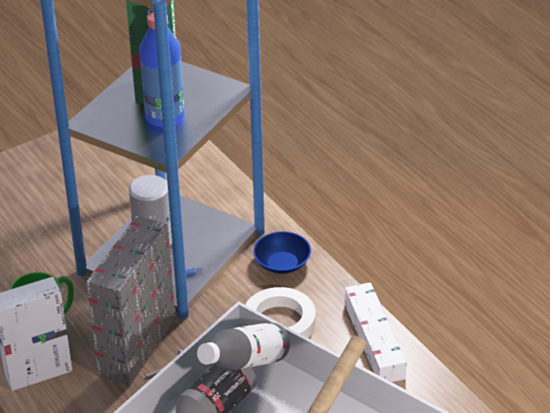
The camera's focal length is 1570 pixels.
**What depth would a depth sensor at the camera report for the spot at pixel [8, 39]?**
about 444 centimeters

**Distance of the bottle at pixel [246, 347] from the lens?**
about 227 centimeters

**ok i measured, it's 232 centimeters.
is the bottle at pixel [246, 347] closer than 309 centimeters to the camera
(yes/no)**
yes

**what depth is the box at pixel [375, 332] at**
about 250 centimeters

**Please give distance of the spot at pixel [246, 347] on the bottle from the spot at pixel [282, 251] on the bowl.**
about 41 centimeters

